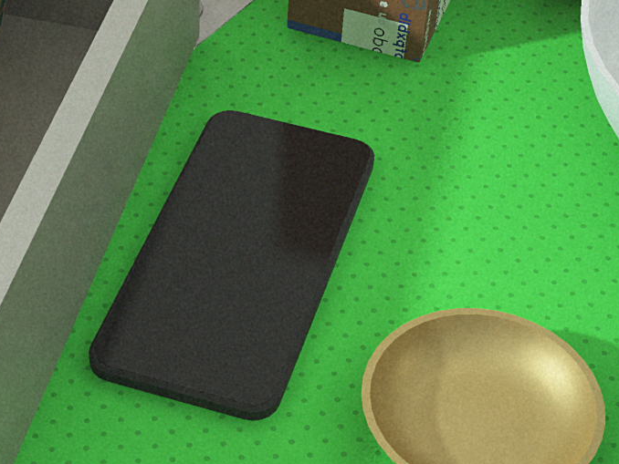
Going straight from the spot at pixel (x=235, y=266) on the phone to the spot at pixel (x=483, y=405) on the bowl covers 109 mm.
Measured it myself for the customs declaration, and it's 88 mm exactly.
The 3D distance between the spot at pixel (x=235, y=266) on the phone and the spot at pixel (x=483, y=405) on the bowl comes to 88 mm.
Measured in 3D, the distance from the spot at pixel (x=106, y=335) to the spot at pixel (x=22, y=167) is 82 mm.
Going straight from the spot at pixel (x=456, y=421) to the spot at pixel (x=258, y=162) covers 118 mm.
